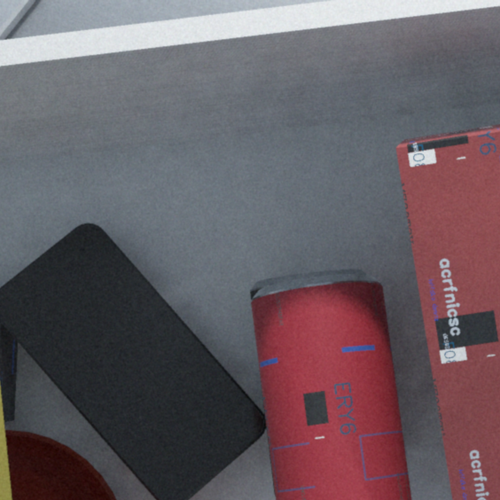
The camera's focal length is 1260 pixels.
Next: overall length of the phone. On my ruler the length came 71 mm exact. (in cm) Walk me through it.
Physical size ~ 7.1 cm (as stated)
So the length is 7.1 cm.
